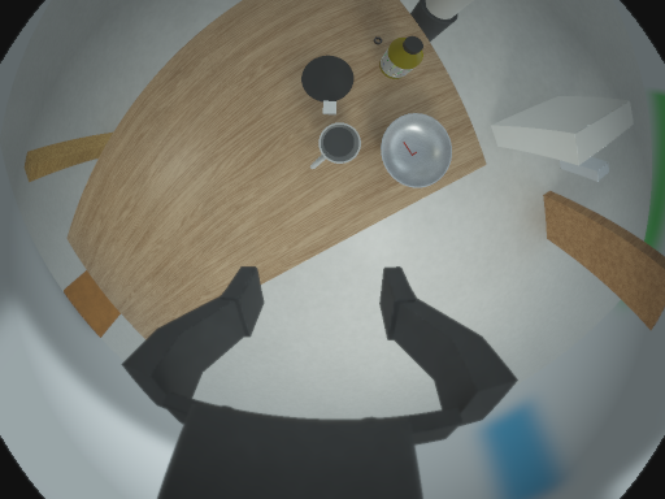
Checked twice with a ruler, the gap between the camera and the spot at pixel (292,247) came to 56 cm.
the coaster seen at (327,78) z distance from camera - 38.4 cm.
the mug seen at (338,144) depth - 44.8 cm.
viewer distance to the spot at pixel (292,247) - 56 cm.
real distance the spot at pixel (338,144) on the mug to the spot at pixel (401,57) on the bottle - 21.7 cm.
